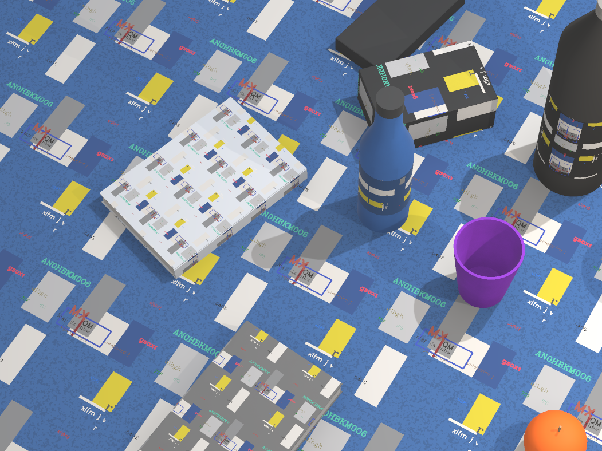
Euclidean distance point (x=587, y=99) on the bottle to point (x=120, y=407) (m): 0.6
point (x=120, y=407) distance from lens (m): 1.69
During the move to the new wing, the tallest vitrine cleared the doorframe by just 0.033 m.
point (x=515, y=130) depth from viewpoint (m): 1.87
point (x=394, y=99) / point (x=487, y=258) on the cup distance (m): 0.25
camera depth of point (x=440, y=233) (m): 1.8
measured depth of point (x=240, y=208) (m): 1.79
